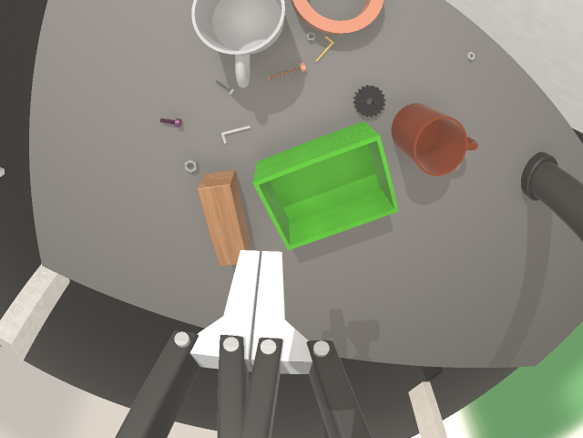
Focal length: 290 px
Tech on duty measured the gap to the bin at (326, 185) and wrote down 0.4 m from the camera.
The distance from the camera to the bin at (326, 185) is 0.4 m.
